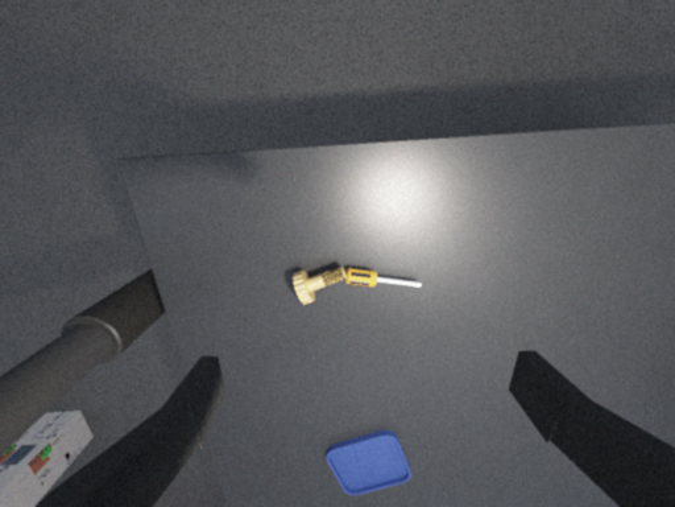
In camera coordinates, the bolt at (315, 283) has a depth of 15 inches.
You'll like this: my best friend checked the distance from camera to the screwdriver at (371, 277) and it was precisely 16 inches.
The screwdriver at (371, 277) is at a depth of 16 inches.
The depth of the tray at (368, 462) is 23 inches.
